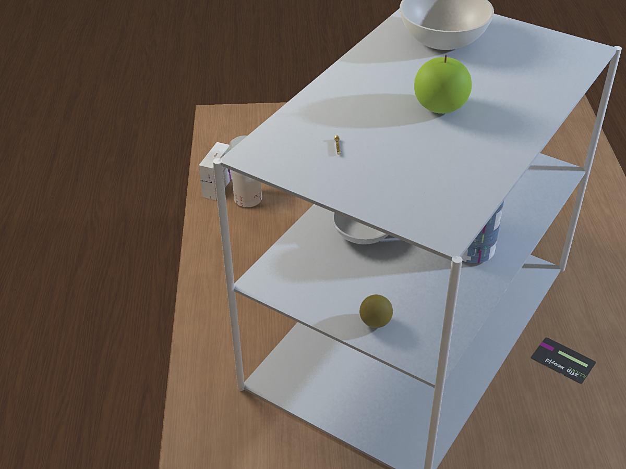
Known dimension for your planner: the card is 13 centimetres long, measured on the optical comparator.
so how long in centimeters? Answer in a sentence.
You said it's 13 centimetres.

